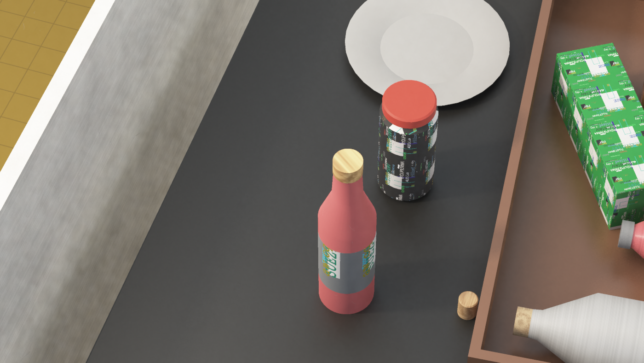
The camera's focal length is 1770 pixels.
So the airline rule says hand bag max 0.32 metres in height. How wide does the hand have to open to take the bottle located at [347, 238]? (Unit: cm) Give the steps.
Distance ≈ 180.5 cm
Endpoints: (318, 231), (376, 231)
Span in the image = 376 − 318 = 58 px
Physical span = distance × span in the image / focal length = 180.5 × 58 / 1770 = 5.9 cm
